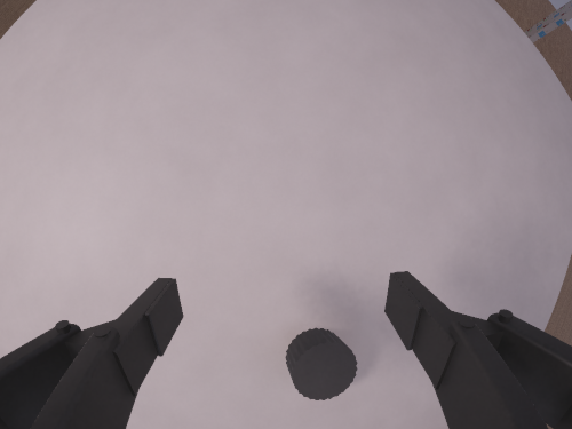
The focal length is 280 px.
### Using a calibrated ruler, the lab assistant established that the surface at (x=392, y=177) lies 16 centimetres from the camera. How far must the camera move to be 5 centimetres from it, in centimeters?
11 centimetres.

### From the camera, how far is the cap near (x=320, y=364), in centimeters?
12.1 centimetres.

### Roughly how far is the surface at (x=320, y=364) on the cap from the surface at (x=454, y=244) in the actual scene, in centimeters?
12 centimetres.

